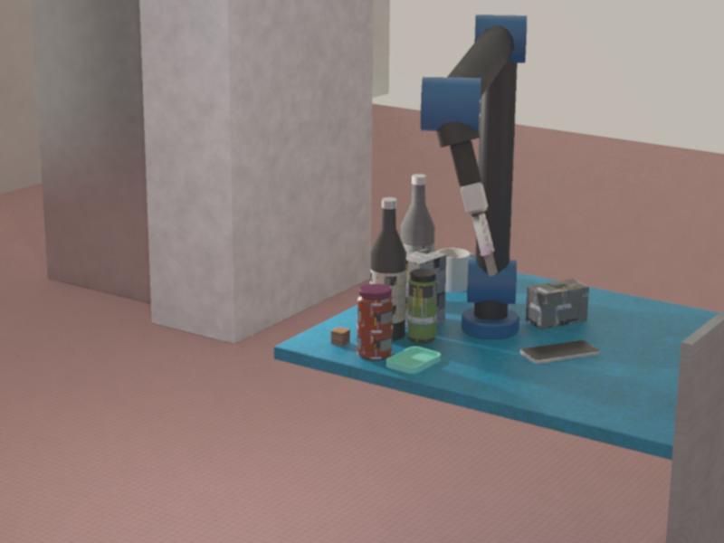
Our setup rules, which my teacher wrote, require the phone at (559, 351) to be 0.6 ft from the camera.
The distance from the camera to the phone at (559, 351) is 10.5 ft.
